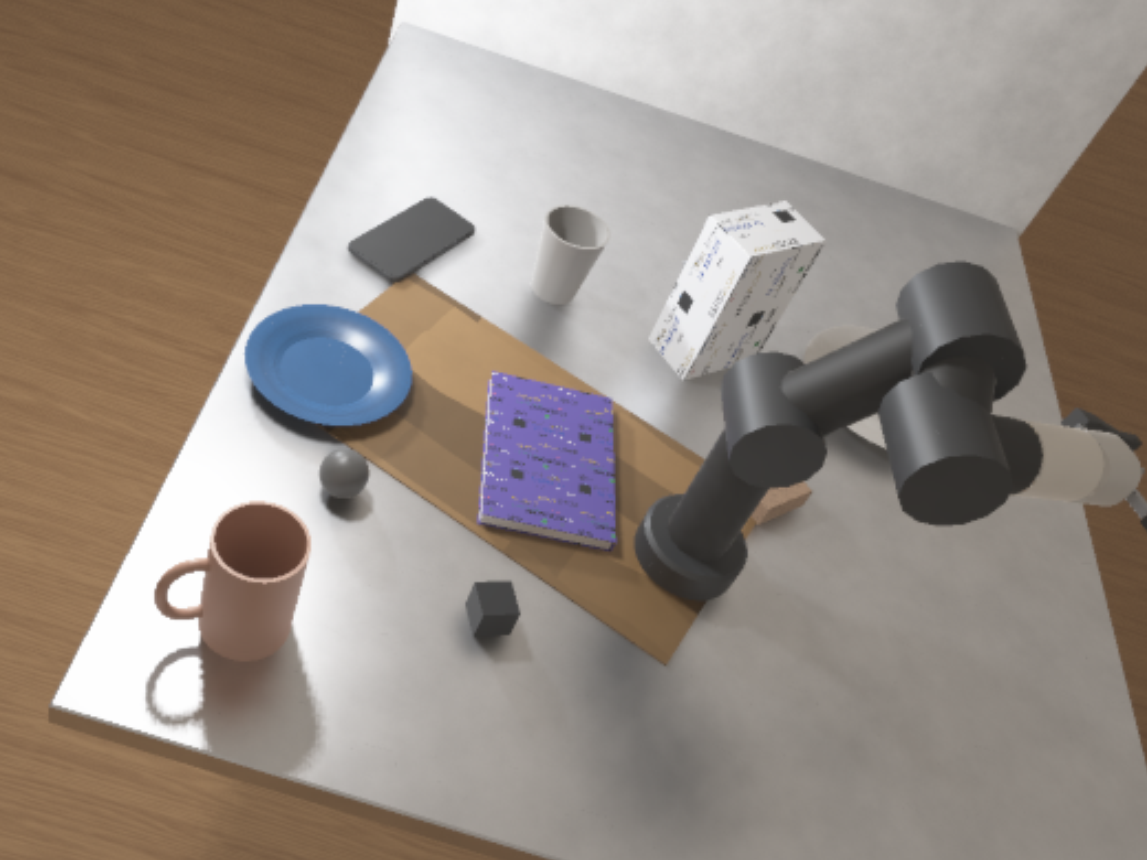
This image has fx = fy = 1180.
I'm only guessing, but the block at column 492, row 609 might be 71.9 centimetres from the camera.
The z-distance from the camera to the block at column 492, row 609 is 94 centimetres.
